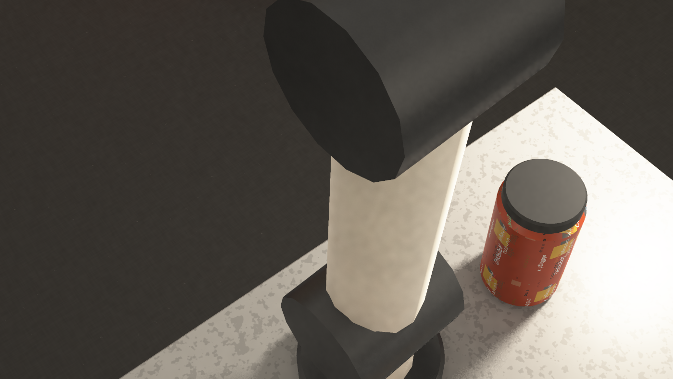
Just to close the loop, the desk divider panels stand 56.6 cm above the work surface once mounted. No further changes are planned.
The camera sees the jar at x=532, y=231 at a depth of 74.8 cm.
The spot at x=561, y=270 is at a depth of 81.2 cm.
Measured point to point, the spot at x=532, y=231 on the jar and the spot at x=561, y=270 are 8.6 cm apart.
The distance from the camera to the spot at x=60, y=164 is 202.6 cm.
